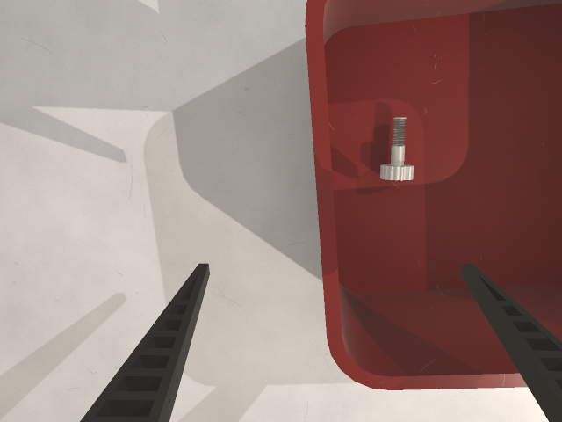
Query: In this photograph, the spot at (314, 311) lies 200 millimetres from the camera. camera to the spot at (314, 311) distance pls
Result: 200 millimetres.
